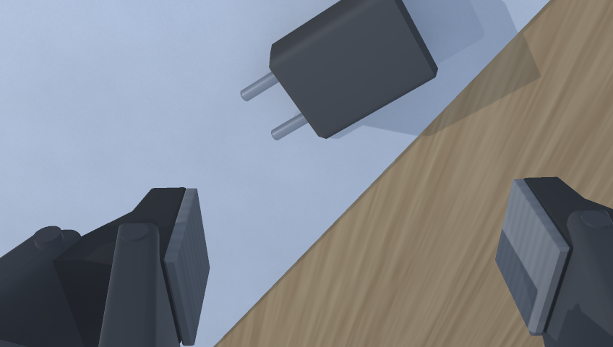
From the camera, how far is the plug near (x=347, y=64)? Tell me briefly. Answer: The depth is 0.171 m.
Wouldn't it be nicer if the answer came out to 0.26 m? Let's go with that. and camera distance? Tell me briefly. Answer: Somewhere near 0.171 m.
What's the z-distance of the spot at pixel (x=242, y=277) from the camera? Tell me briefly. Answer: That's 0.247 m.
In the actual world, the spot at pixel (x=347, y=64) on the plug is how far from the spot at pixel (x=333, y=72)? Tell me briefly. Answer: About 0.005 m.
